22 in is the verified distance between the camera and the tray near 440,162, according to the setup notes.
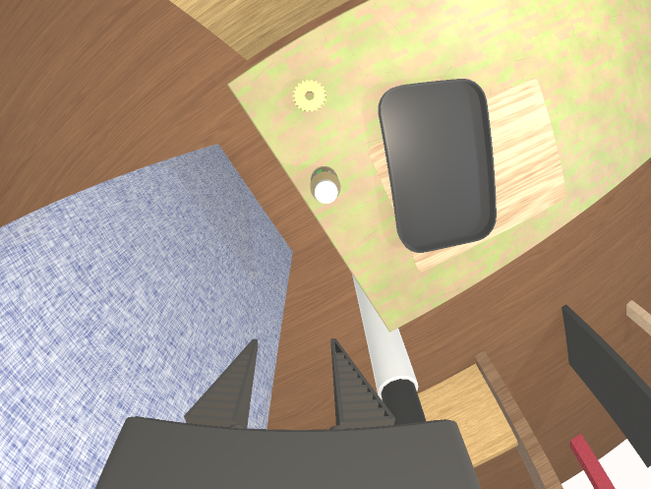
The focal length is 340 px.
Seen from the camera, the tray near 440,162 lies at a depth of 22 in.
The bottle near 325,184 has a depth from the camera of 18 in.
